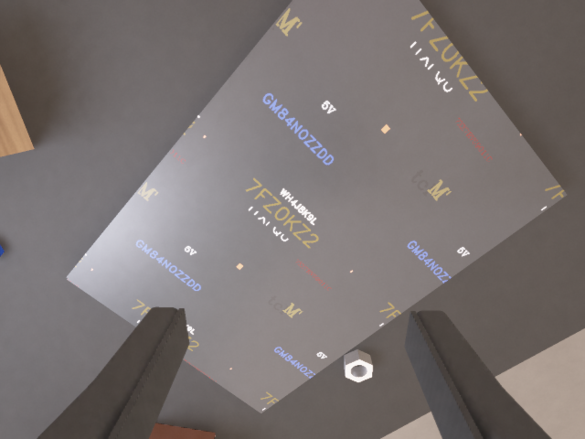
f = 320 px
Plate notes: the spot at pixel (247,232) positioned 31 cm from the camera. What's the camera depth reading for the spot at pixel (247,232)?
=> 31 cm
